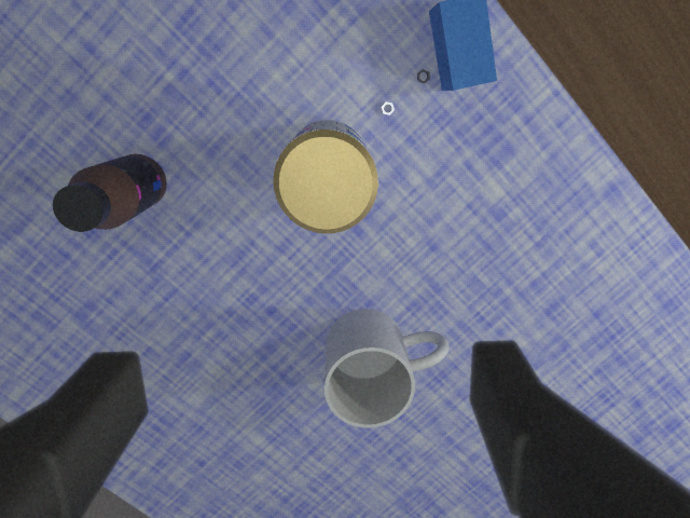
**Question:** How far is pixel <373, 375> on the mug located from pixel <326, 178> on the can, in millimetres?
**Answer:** It's about 241 millimetres.

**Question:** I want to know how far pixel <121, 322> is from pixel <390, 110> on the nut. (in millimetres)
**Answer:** They're about 302 millimetres apart.

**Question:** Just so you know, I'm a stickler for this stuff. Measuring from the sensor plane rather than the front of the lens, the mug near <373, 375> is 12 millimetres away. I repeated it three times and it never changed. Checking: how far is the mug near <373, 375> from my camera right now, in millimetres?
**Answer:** Roughly 506 millimetres. The 12 millimetres figure must have the wrong number or unit.

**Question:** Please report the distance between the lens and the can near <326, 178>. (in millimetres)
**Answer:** 331 millimetres.

